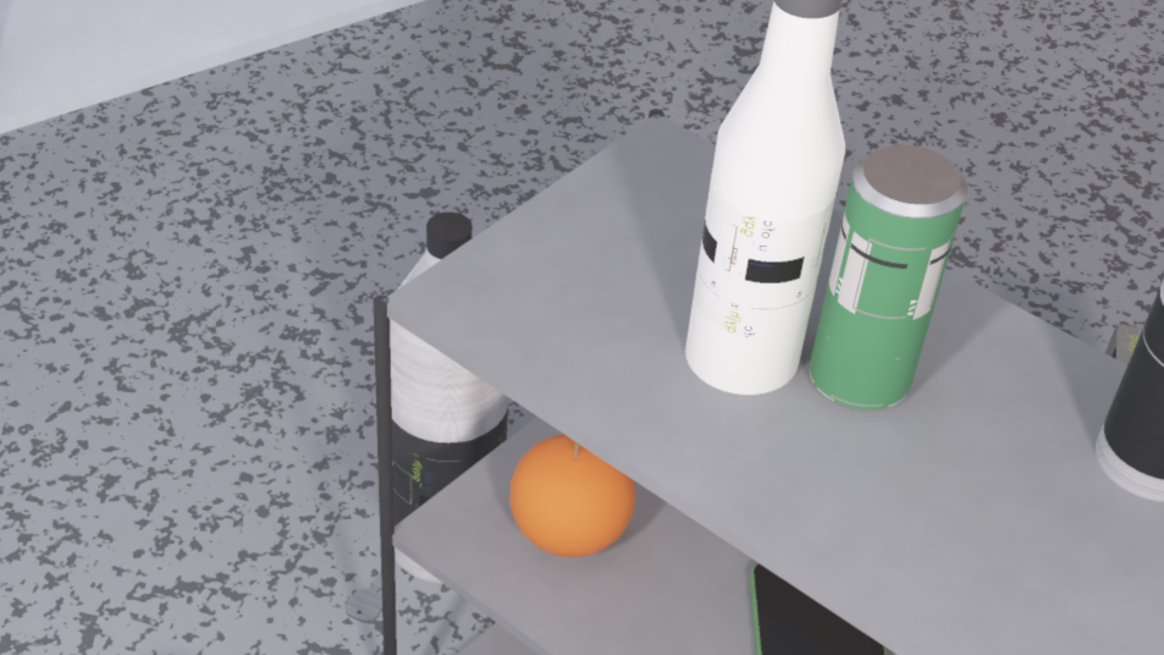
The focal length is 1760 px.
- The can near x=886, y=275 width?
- approximately 5.1 centimetres
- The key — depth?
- approximately 132.6 centimetres
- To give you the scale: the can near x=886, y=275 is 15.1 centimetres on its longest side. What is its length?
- 15.1 centimetres
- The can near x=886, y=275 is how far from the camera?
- approximately 91.4 centimetres
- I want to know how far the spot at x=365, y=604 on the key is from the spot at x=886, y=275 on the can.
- approximately 63.9 centimetres
